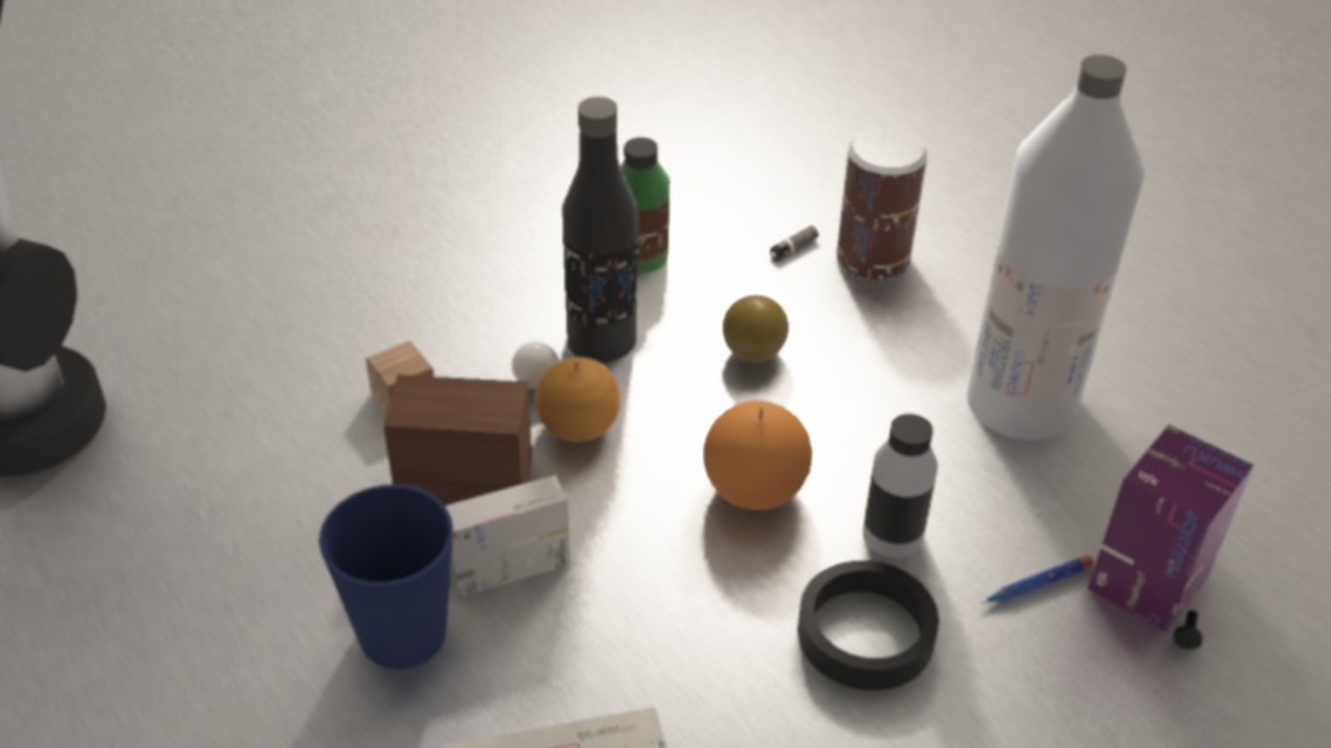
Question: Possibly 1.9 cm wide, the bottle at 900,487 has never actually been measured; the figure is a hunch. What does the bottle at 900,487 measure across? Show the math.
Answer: Depth: about 109.1 cm
Edges: (871, 479), (934, 491)
Apparent span = sqrt((934 - 871)^2 + (491 - 479)^2) = 64 px
Focal length: about 1550 px
True span = depth * apparent span / focal length = 109.1 * 64 / 1550 = 4.5 cm
